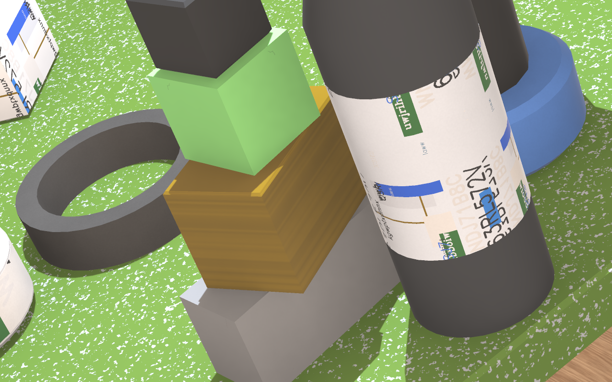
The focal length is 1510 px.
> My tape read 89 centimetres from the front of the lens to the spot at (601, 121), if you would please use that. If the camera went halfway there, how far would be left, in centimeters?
44.5 centimetres
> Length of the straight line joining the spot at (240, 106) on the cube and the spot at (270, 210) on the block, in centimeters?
5.2 centimetres
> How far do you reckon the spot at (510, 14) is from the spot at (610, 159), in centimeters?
10 centimetres
